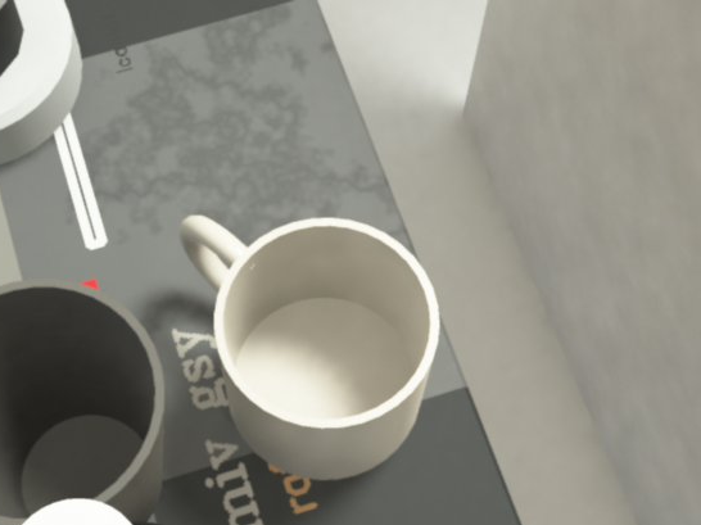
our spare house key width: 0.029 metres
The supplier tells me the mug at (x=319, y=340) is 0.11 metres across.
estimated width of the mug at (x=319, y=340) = 0.11 metres
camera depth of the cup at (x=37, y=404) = 0.677 metres
